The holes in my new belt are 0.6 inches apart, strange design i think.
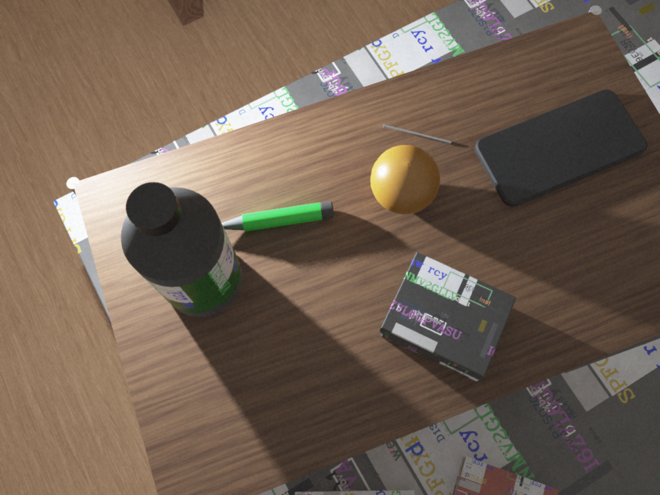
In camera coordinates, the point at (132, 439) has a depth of 62.3 inches.
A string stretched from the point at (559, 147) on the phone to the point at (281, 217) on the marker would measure 9.8 inches.
